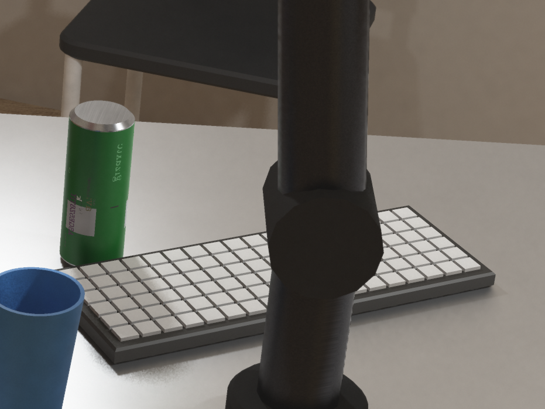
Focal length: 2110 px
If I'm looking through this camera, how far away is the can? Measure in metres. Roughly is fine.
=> 1.7 m
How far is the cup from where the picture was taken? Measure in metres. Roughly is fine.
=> 1.5 m
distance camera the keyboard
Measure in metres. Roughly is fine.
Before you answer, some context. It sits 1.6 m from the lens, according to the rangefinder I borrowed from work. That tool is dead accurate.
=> 1.6 m
